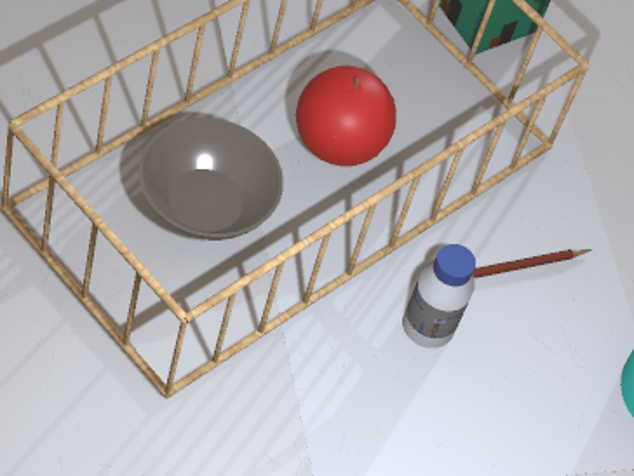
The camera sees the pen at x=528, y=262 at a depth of 1.63 m.
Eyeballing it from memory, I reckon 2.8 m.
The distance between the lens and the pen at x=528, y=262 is 1.63 m.
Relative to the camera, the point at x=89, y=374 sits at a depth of 1.51 m.
